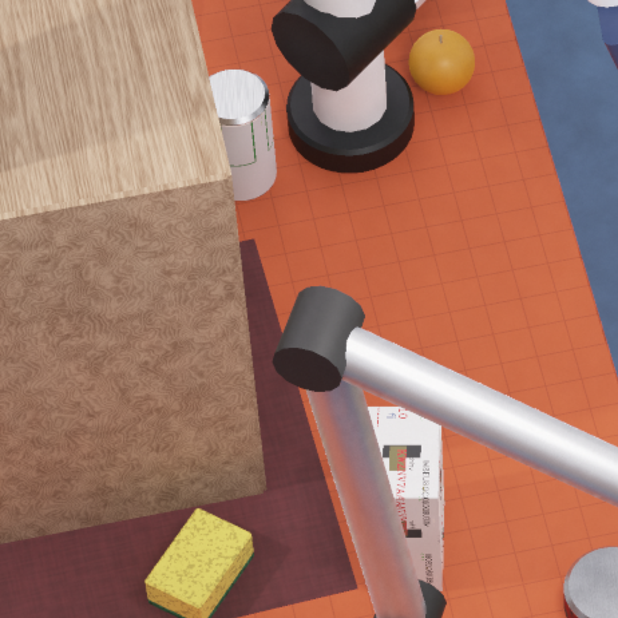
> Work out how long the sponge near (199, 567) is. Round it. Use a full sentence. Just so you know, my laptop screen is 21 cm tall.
The overall length of the sponge near (199, 567) works out to 9 cm.
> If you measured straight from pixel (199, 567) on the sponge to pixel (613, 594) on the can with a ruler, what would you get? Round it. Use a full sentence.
The Euclidean distance from pixel (199, 567) on the sponge to pixel (613, 594) on the can measures 36 cm.
